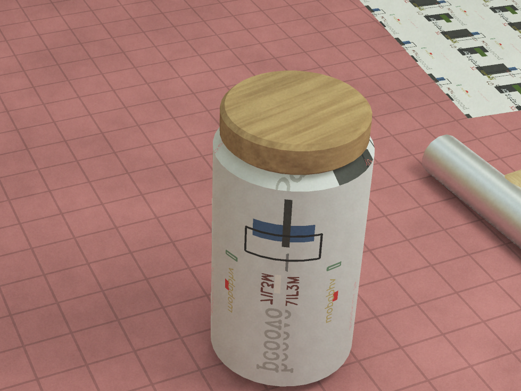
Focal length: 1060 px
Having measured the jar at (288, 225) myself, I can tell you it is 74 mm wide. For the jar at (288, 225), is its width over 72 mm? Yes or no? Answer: yes
